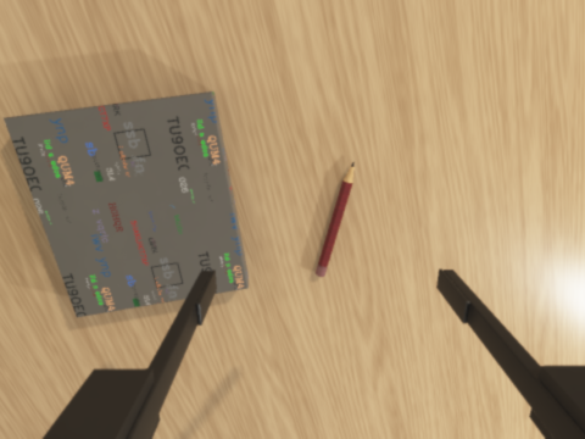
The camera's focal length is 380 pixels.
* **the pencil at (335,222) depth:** 27.8cm
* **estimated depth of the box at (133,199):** 24.2cm
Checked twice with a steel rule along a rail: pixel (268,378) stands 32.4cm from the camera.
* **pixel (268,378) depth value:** 32.4cm
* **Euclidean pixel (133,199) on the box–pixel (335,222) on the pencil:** 13.9cm
